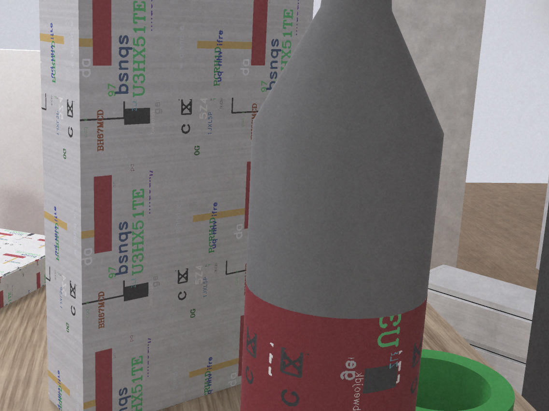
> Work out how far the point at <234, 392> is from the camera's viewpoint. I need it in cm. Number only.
58.5
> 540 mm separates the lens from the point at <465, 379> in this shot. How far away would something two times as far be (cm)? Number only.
108
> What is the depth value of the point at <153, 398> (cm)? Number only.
54.8
